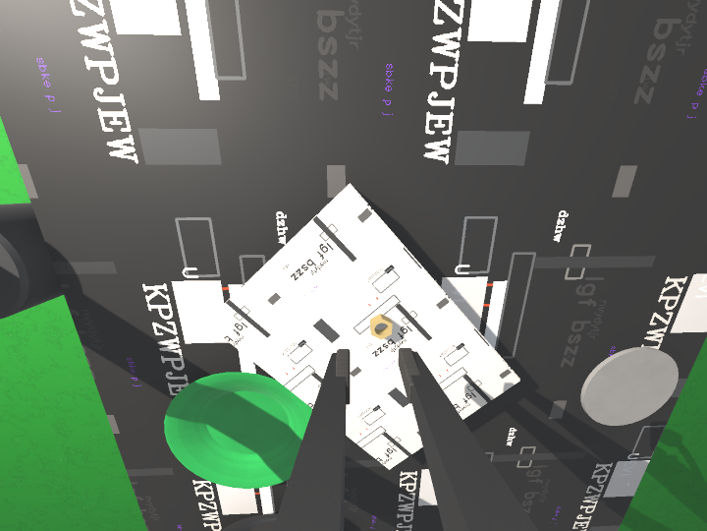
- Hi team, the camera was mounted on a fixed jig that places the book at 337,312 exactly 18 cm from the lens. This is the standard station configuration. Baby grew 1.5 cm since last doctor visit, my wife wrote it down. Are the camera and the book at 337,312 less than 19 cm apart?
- Yes
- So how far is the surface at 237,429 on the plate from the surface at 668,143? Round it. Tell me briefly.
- 41 cm
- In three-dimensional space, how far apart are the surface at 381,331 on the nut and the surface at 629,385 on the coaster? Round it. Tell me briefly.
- 25 cm
